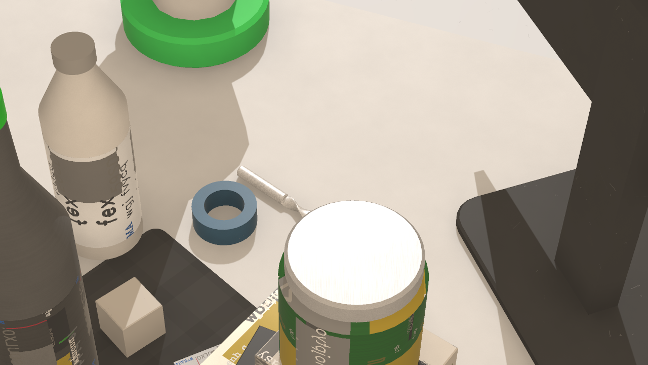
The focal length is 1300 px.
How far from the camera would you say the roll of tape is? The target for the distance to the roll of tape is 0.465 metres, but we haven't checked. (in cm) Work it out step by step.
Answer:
True size ~ 5.1 cm
Opposite edges: (192, 212), (256, 212)
Size in pixels = 256 - 192 = 64 px
Depth = focal length * true size / size in pixels = 1300 * 5.1 / 64 = 103.6 cm
